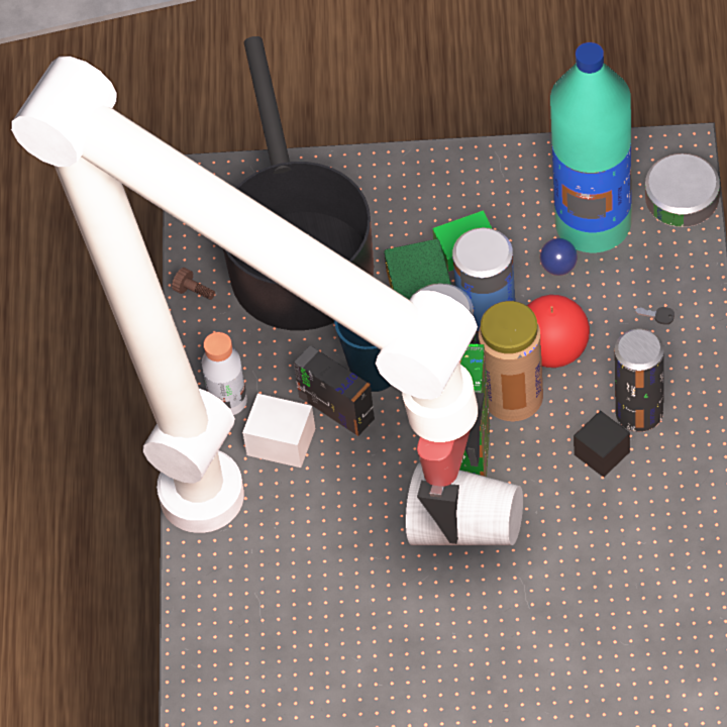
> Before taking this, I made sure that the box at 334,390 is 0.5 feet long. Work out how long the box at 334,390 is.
0.5 feet.
